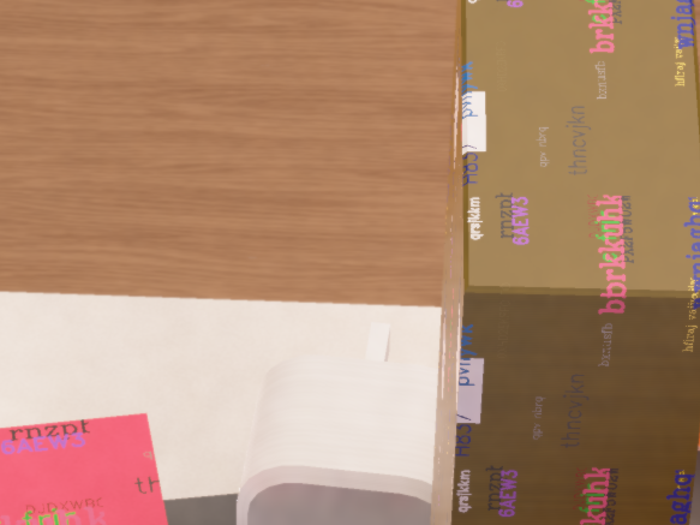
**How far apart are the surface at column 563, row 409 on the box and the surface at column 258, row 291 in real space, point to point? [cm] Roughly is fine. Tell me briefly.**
151 cm

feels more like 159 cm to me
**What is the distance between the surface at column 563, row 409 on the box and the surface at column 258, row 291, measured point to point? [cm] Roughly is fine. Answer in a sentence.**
The distance is about 151 cm.

